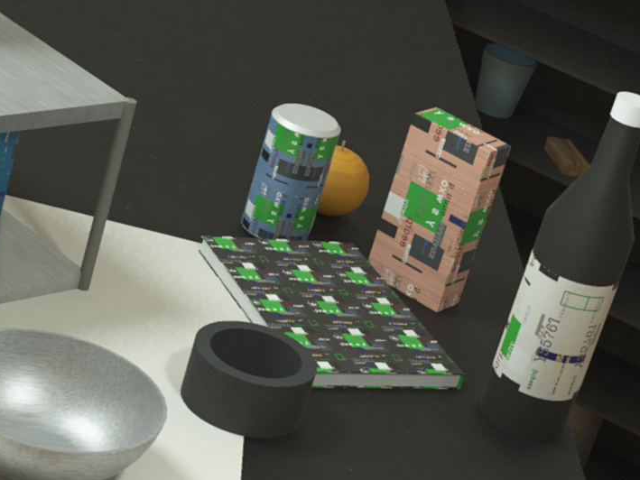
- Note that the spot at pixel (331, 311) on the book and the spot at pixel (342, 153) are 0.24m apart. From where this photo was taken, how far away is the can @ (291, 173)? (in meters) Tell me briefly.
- Depth: 1.92m.
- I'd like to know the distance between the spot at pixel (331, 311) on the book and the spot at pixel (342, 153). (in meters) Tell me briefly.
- It's 0.24m.
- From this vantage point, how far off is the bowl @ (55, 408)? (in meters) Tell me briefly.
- That's 1.57m.
